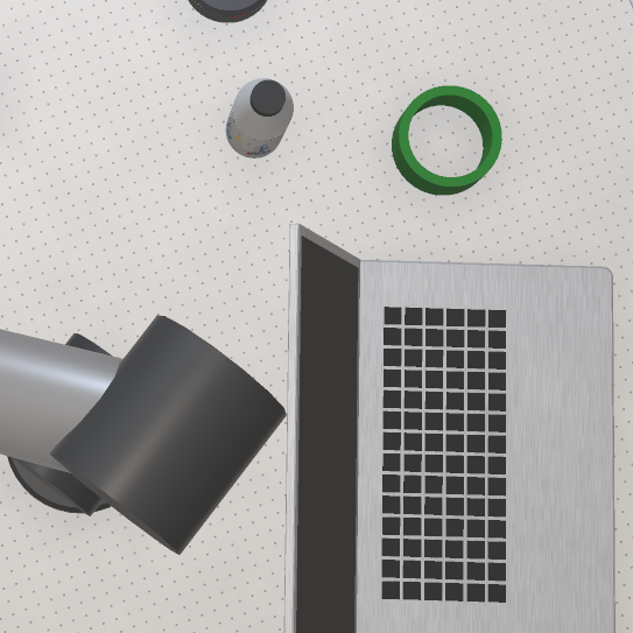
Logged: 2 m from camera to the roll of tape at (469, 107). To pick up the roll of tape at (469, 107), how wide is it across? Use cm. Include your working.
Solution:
Depth ≈ 200.0 cm (given)
Edge pixels: (406, 108), (486, 172)
Size in the image = √((486 − 406)² + (172 − 108)²) = 102 px
Focal length ≈ 2360 px
True size = depth × size in the image ÷ focal length = 200.0 × 102 ÷ 2360 = 8.6 cm
